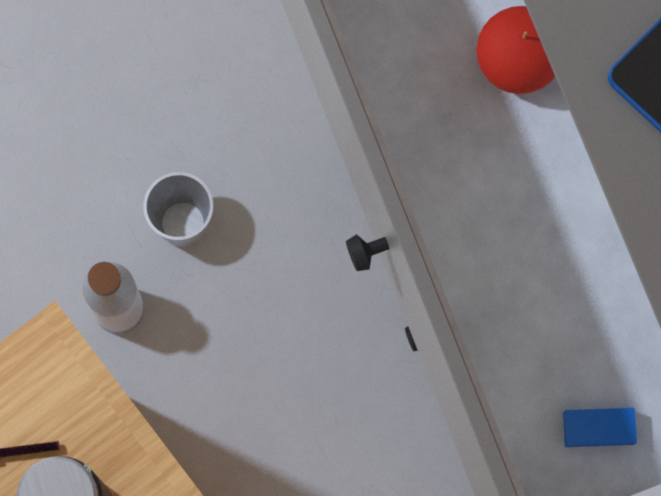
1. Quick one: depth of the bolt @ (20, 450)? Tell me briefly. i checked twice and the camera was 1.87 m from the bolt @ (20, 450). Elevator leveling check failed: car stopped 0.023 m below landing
1.87 m.
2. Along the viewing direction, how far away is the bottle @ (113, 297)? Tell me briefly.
Depth: 2.27 m.
